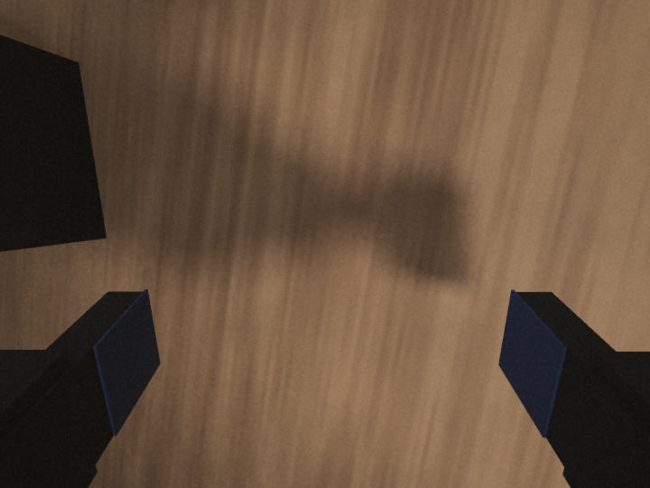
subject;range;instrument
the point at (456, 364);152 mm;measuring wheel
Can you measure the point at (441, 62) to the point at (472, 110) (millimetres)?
About 19 mm

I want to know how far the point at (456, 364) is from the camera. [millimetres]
152 mm

